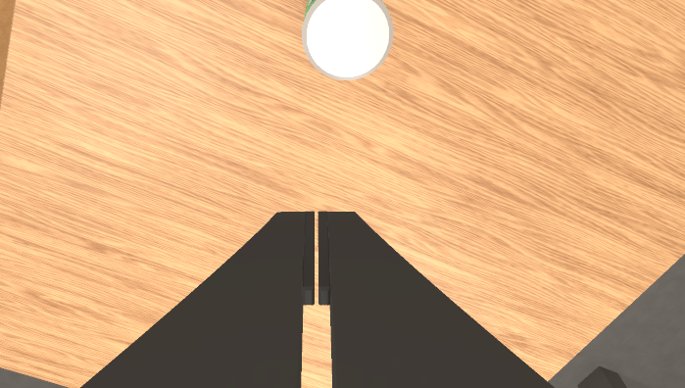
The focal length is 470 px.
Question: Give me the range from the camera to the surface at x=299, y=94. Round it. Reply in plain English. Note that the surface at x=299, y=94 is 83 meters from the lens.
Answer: That 83 meters doesn't fit this picture. I'd estimate 0.51 meters.

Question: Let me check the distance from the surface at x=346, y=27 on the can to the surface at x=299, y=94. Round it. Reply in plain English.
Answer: Roughly 0.15 meters in a straight line.

